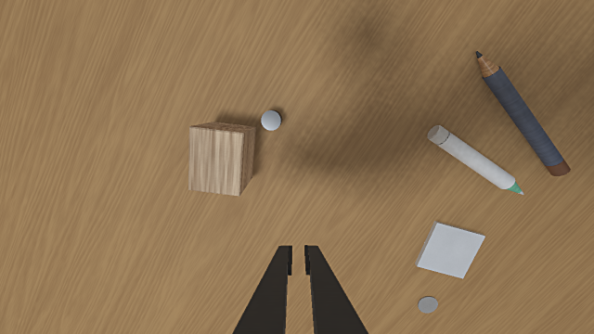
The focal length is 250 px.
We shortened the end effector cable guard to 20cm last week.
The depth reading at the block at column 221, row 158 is 19.6cm.
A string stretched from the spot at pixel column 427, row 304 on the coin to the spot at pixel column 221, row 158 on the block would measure 28.9cm.
